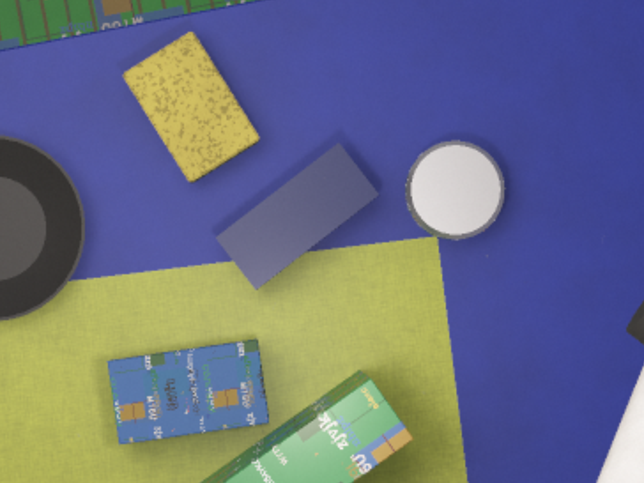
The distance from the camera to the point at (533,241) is 2.62 meters.
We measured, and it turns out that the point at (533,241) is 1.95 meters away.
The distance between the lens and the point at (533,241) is 1.95 meters.
